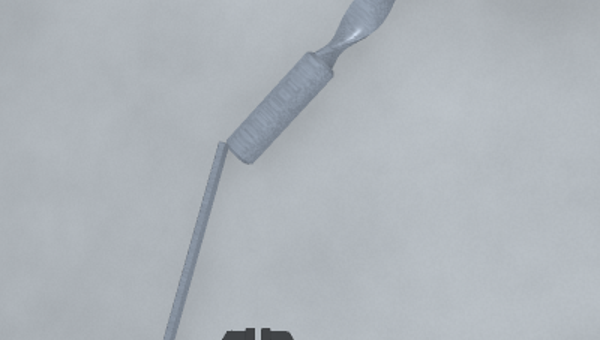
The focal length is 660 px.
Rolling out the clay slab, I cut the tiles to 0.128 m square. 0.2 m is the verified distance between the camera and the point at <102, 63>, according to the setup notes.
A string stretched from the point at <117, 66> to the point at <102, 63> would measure 0.006 m.
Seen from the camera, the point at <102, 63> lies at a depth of 0.2 m.
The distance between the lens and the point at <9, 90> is 0.209 m.
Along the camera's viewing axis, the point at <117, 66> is 0.198 m out.
